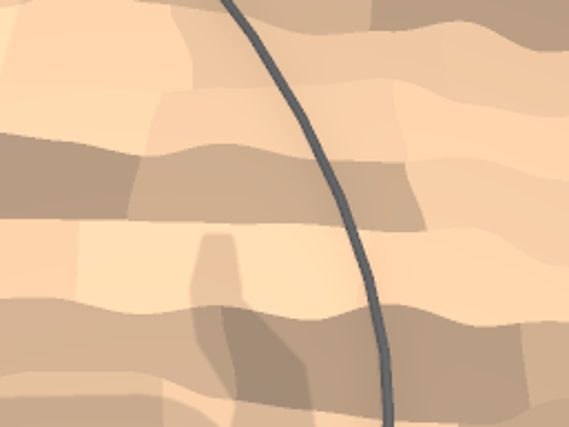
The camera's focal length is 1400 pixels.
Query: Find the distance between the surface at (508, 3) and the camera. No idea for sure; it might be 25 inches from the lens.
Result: I'd say 18.6 inches.
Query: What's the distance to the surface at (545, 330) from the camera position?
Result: 16.9 inches, roughly.
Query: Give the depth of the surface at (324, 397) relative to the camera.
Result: The surface at (324, 397) sits about 16.3 inches away.
